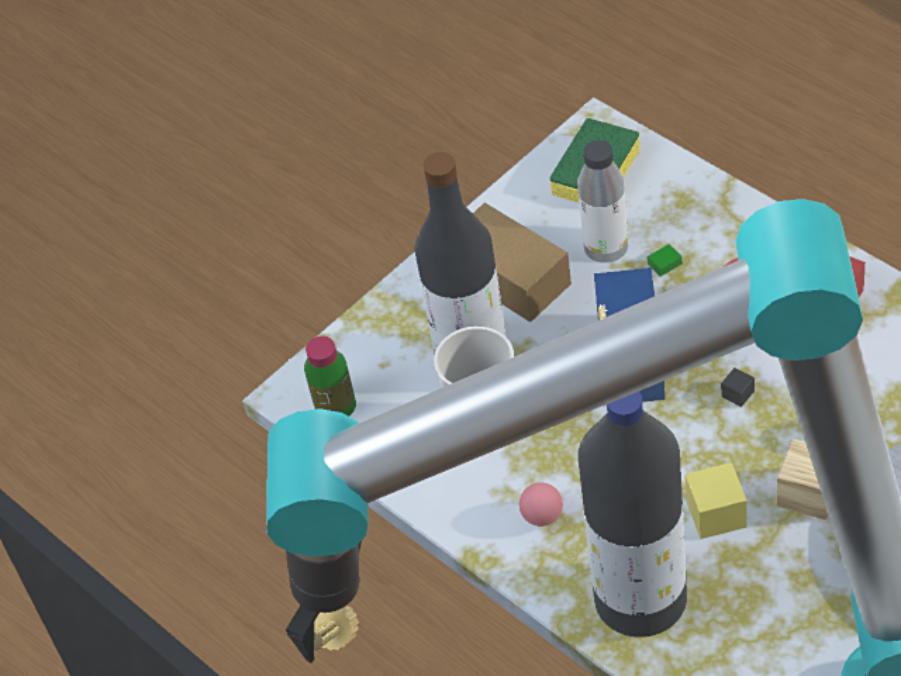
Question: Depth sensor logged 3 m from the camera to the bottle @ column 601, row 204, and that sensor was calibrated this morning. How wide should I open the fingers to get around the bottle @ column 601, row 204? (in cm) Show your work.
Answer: Depth ~ 300.0 cm, as given
Edges: (580, 203), (624, 199)
Apparent span = sqrt((624 - 580)**2 + (203 - 199)**2) = 44 px
Focal length ~ 2090 px
Real span = depth * apparent span / focal length = 300.0 * 44 / 2090 = 6.3 cm
